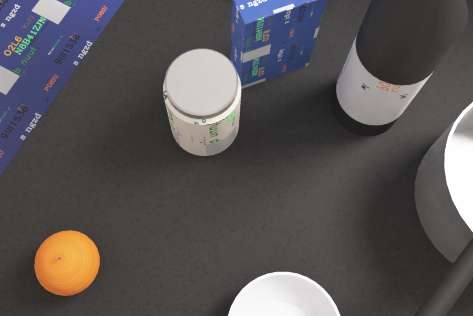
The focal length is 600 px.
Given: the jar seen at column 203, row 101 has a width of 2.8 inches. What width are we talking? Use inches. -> 2.8 inches
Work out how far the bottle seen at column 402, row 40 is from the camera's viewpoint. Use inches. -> 18.5 inches
